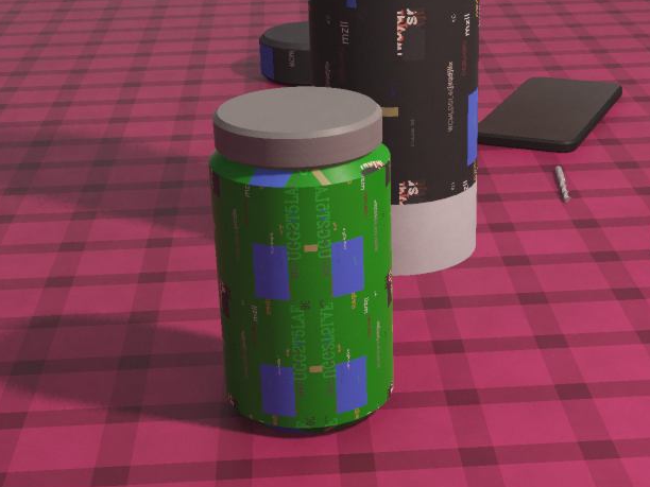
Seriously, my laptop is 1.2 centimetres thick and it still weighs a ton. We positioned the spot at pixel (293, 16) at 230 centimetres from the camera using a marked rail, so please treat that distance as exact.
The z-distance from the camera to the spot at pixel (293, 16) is 230 centimetres.
